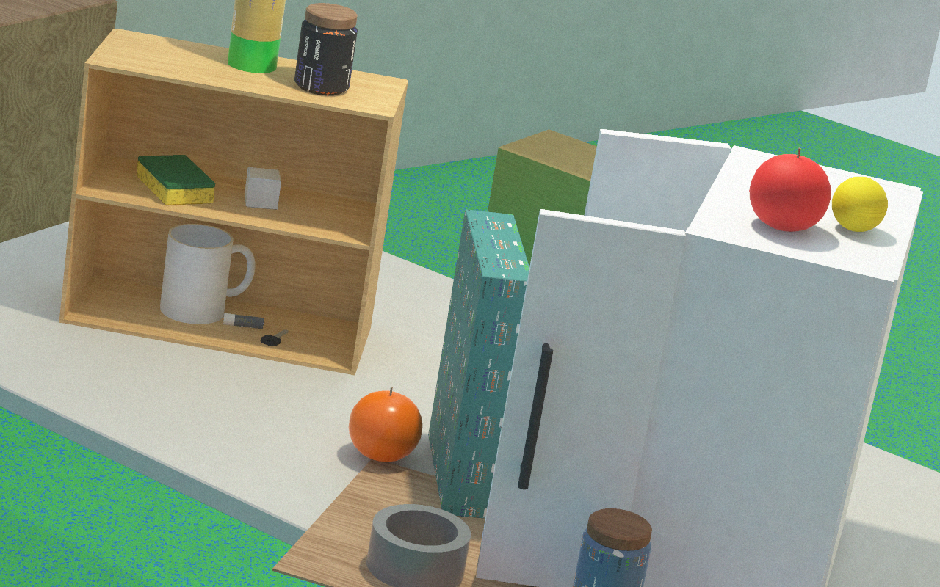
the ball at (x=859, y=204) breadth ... 0.2 ft
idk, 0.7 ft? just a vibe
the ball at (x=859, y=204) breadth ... 0.2 ft
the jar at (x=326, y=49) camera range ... 9.5 ft
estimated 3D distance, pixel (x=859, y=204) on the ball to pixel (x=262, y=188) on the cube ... 2.7 ft
